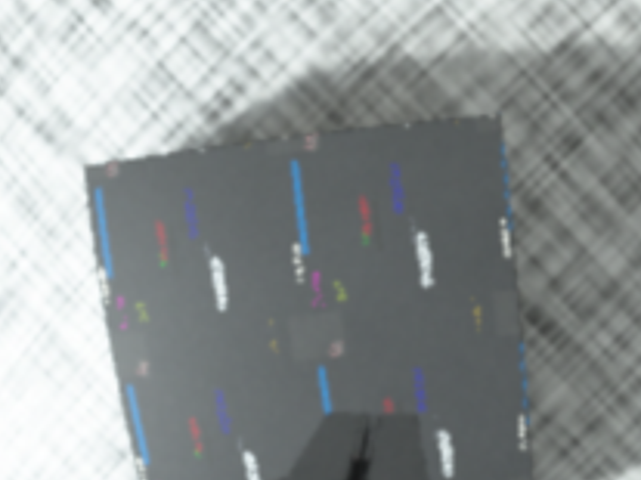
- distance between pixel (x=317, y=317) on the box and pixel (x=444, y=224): 2 inches
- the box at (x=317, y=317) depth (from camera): 9.3 inches
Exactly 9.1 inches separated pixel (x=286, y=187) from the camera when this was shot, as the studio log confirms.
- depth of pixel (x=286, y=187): 9.1 inches
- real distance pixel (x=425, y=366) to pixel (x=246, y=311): 2.5 inches
